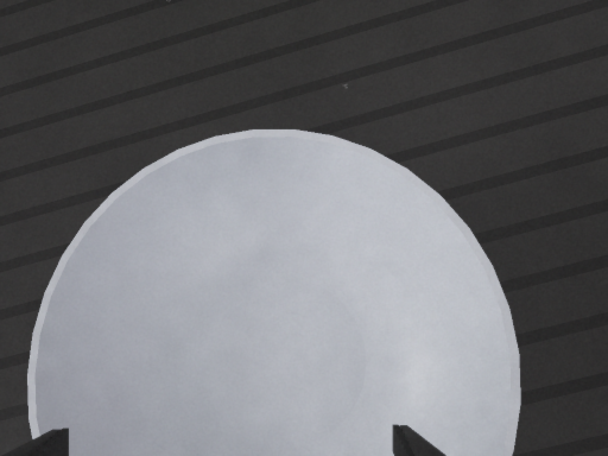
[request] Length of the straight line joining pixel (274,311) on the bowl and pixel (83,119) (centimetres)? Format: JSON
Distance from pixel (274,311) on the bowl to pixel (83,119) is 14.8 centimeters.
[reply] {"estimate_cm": 14.8}
